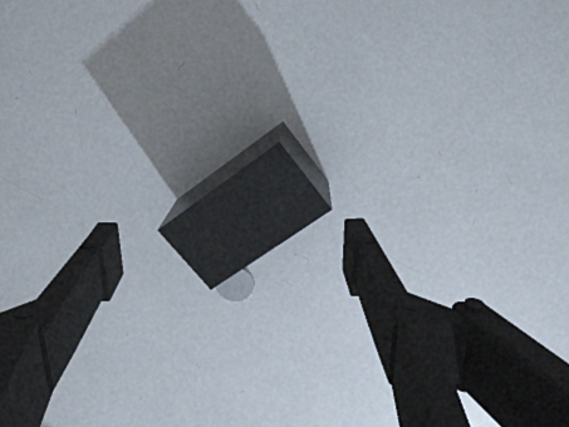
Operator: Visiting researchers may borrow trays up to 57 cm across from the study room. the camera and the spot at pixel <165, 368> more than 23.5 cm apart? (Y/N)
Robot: Y
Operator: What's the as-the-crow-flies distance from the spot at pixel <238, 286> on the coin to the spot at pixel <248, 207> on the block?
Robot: 7.2 cm
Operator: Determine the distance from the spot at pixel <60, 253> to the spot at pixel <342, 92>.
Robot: 17.3 cm
